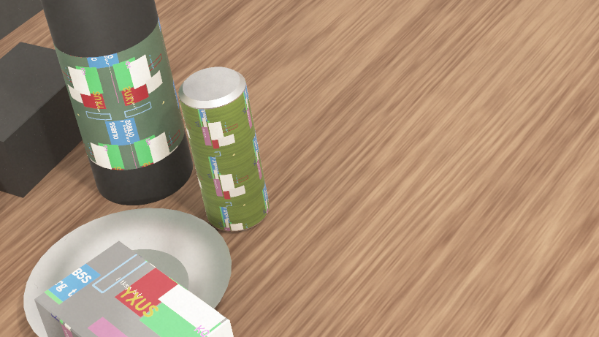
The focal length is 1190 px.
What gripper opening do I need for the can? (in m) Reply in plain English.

In reality, the can is 0.052 m wide.

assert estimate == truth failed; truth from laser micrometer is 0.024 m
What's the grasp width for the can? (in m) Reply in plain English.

The can has a width of 0.024 m.

